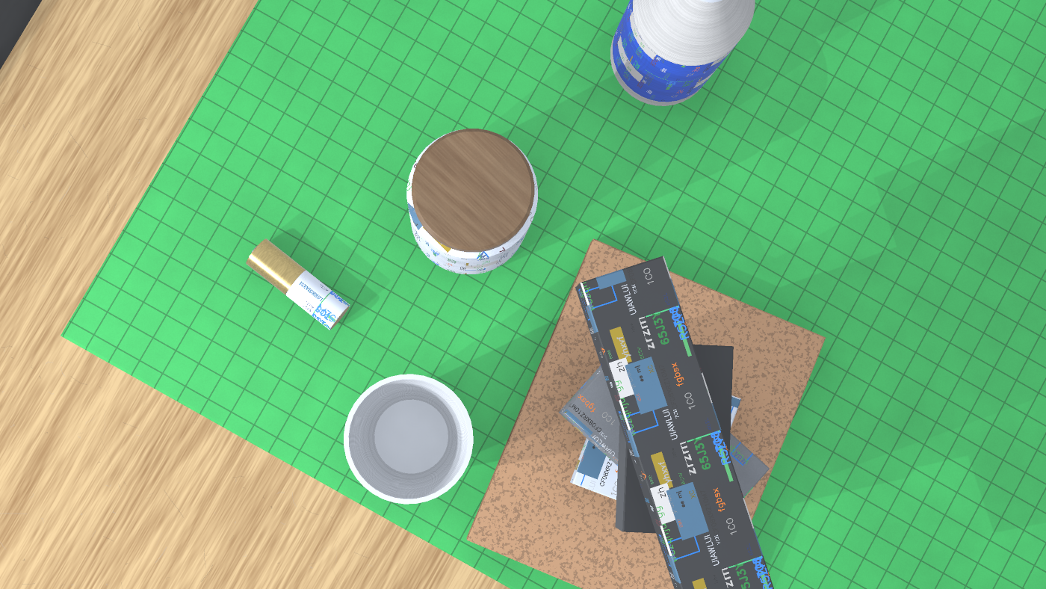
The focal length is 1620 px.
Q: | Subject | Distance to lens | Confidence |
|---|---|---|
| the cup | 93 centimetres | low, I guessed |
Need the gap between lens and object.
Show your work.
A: Real size ≈ 7.7 cm
Edges: (344, 439), (472, 439)
Apparent size = 472 − 344 = 128 px
Depth = focal length × real size ÷ apparent size = 1620 × 7.7 ÷ 128 = 97.5 cm
